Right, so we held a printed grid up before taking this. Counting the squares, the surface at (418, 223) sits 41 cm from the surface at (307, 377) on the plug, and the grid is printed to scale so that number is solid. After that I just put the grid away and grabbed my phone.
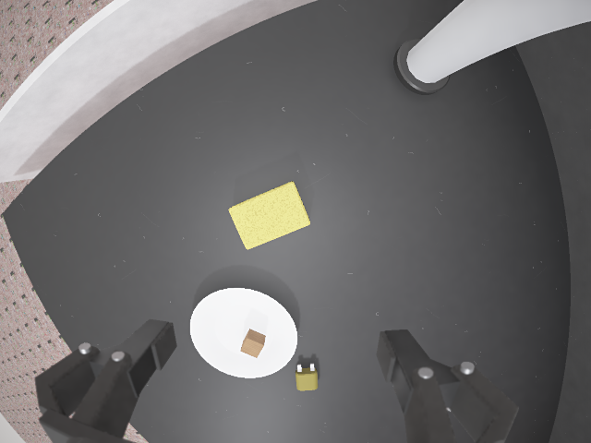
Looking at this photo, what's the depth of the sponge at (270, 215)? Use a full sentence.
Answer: The camera sees the sponge at (270, 215) at a depth of 50.9 cm.
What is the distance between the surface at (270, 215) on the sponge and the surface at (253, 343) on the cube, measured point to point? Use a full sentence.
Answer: The segment joining the surface at (270, 215) on the sponge and the surface at (253, 343) on the cube has a length of 26.3 cm.
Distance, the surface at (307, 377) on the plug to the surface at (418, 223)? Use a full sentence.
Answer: In the real scene, the surface at (307, 377) on the plug and the surface at (418, 223) are separated by 41 cm, point to point.
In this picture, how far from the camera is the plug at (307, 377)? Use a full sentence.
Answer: Seen from the camera, the plug at (307, 377) lies at a depth of 58.9 cm.
